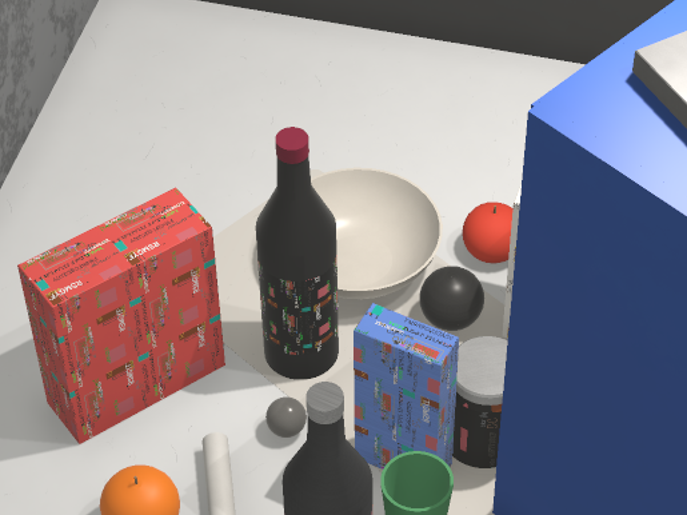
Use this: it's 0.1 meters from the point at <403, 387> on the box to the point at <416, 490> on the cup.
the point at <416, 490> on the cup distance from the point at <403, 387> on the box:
0.1 meters
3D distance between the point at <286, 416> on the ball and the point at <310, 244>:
0.2 meters
